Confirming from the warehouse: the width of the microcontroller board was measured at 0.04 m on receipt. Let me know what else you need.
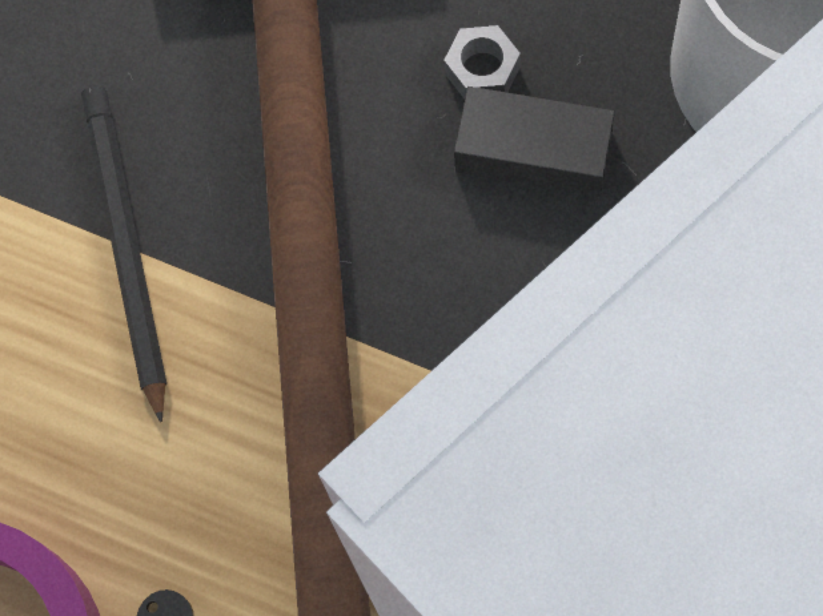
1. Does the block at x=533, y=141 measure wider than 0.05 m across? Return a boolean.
False
